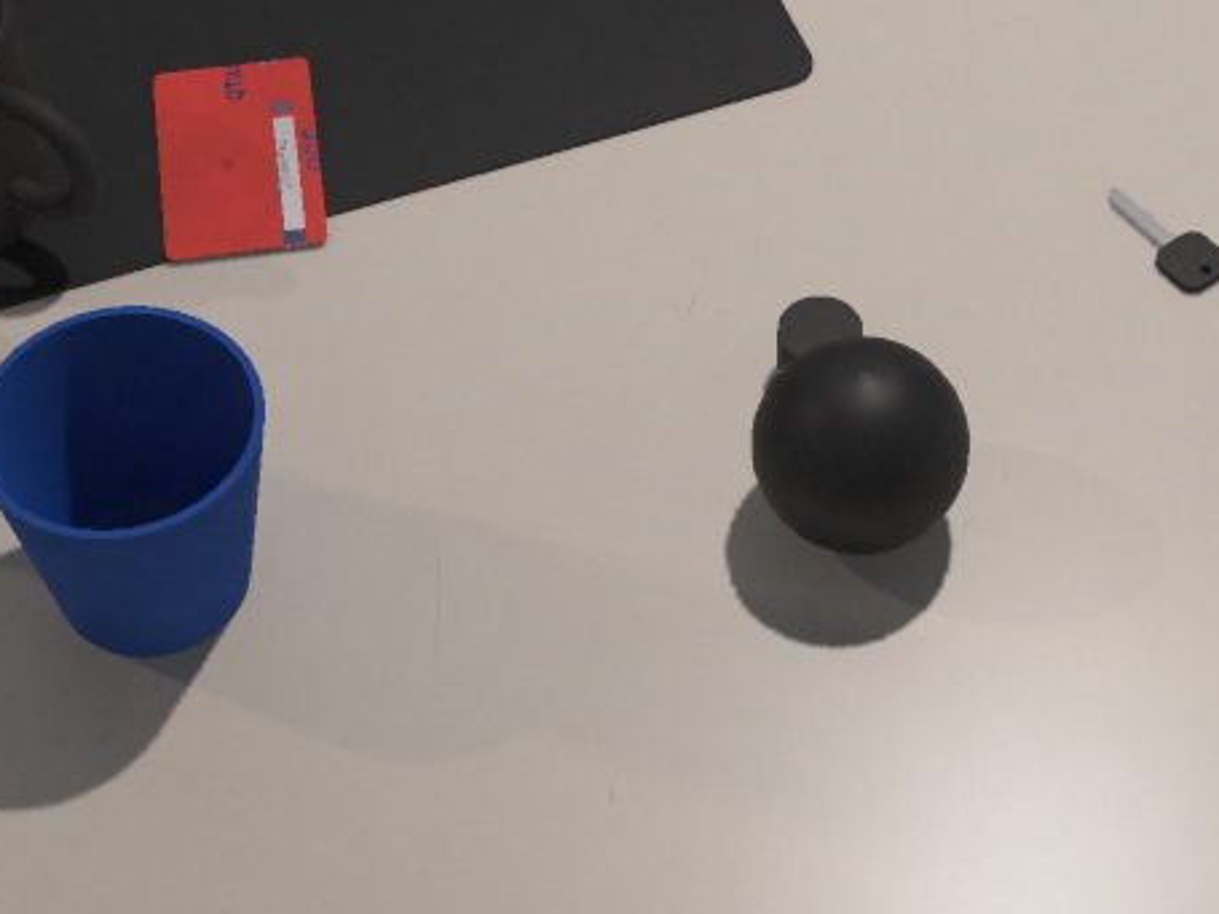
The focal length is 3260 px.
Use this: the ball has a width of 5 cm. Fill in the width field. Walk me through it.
True span: about 5.0 cm, as given
Answer: 5.0 cm
